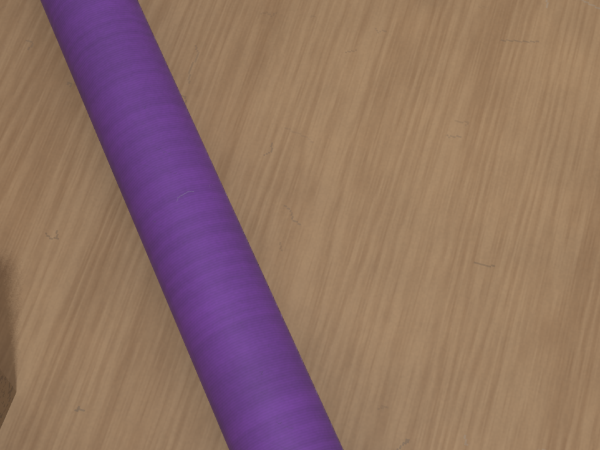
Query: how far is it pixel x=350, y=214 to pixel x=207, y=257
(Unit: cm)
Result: 5 centimetres
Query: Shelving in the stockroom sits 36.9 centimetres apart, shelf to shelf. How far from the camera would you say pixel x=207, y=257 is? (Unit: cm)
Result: 29.3 centimetres
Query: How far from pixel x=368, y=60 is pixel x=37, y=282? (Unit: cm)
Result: 11.2 centimetres
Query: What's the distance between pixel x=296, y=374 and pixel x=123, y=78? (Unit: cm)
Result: 9.1 centimetres
